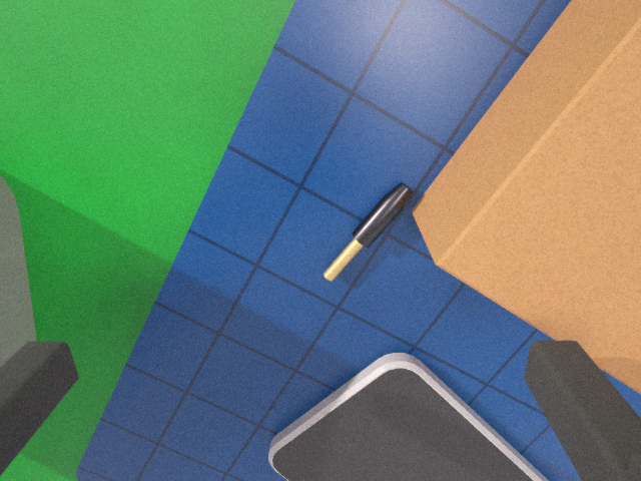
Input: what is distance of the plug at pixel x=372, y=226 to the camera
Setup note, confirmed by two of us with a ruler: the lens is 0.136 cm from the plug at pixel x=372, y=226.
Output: That 0.136 cm doesn't fit this picture. I'd estimate 0.136m.
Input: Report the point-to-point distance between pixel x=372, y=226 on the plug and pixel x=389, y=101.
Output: About 0.038m.
